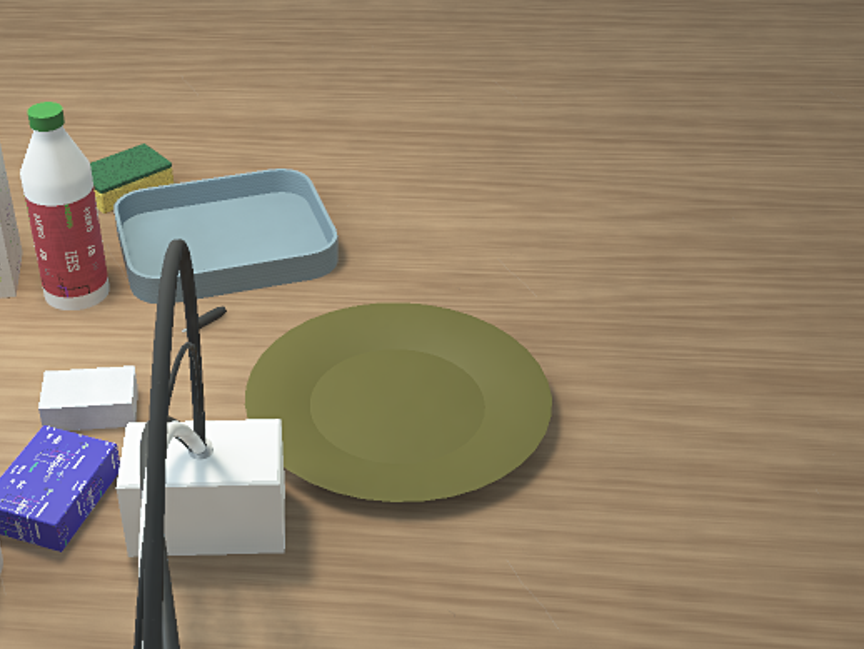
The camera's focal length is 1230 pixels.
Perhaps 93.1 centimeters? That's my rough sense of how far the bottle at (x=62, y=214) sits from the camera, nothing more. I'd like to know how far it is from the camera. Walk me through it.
Physical span ~ 19.7 cm
Endpoints: (43, 102), (80, 309)
Apparent span = sqrt((80 - 43)**2 + (309 - 102)**2) = 210 px
Distance = focal length * physical span / apparent span = 1230 * 19.7 / 210 = 115.4 cm
